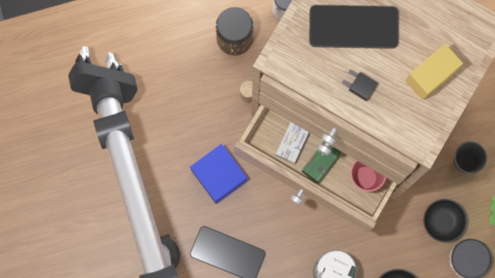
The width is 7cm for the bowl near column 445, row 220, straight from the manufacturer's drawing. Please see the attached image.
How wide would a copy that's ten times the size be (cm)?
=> 70cm
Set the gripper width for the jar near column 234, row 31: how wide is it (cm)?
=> approx. 6cm
